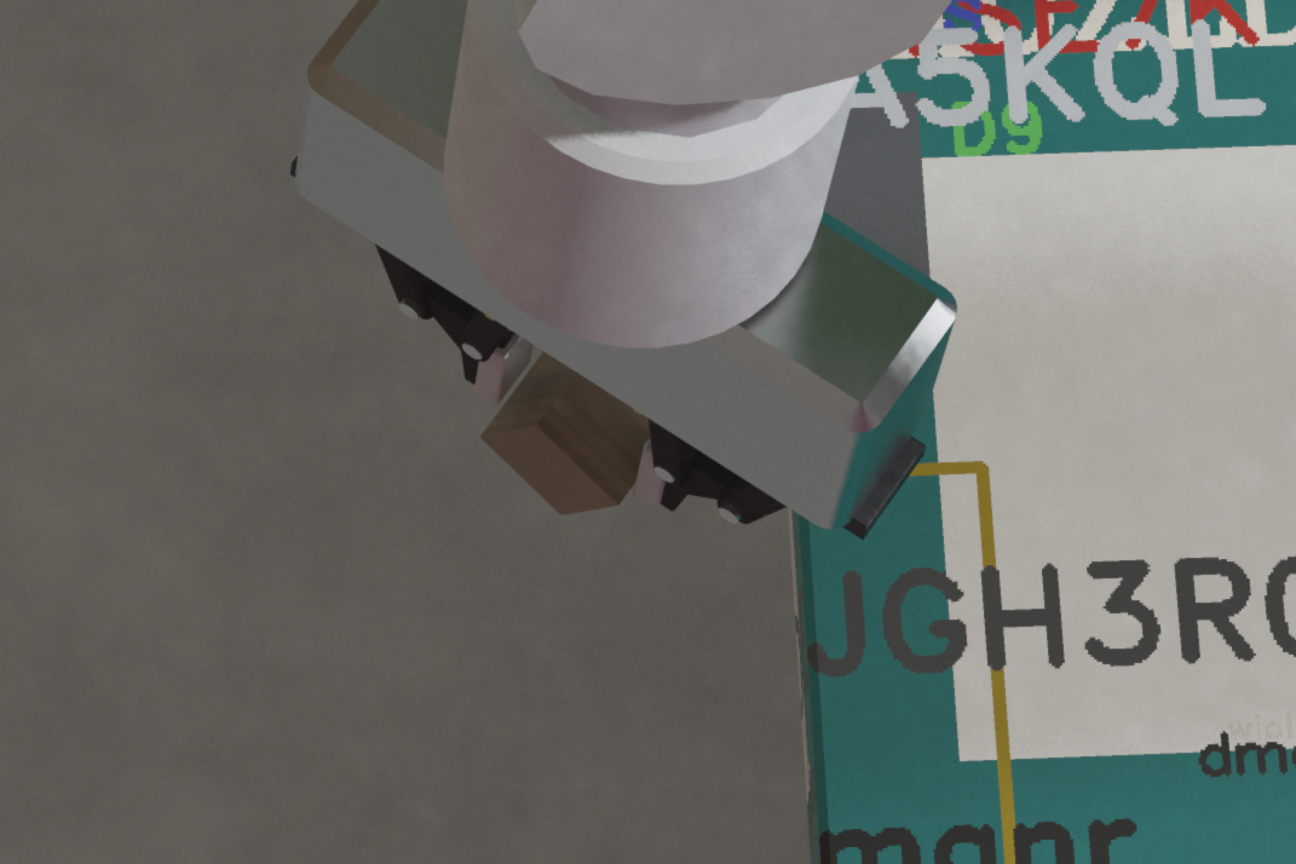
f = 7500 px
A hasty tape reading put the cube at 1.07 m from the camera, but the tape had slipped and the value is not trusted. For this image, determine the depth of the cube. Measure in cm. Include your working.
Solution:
Physical size ≈ 3.1 cm
Edge pixels: (511, 397), (631, 486)
Size in pixels = √((631 − 511)² + (486 − 397)²) = 149 px
Distance = focal length × physical size ÷ size in pixels = 7500 × 3.1 ÷ 149 = 156.0 cm
